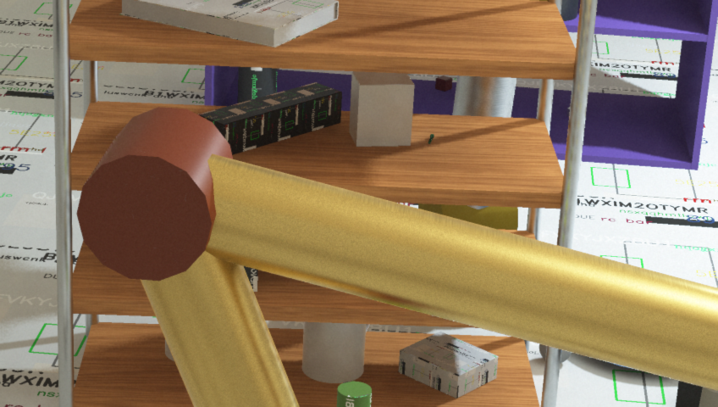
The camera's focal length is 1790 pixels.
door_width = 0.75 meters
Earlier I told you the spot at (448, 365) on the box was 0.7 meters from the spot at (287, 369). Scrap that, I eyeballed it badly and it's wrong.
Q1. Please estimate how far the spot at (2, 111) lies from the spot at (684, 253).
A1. 1.12 meters

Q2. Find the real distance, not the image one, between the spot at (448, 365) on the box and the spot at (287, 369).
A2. 0.19 meters

